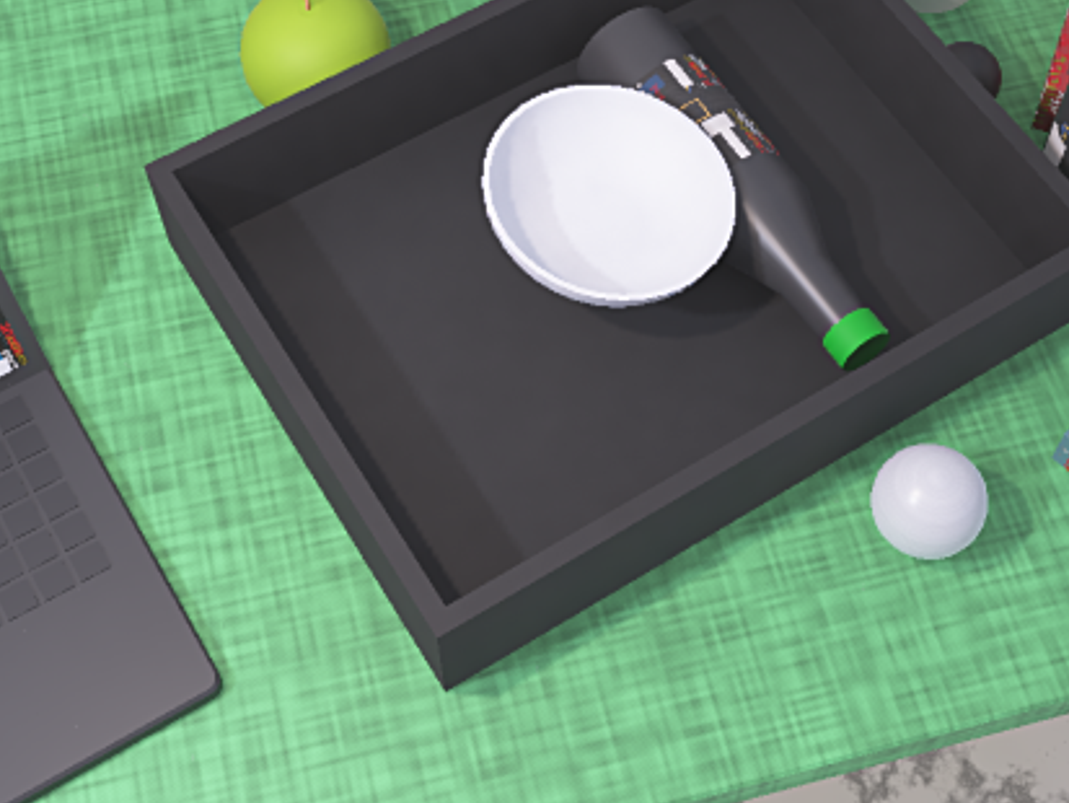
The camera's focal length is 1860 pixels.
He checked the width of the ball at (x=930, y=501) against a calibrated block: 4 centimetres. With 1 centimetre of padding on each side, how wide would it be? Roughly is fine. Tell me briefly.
That comes to 6 centimetres.
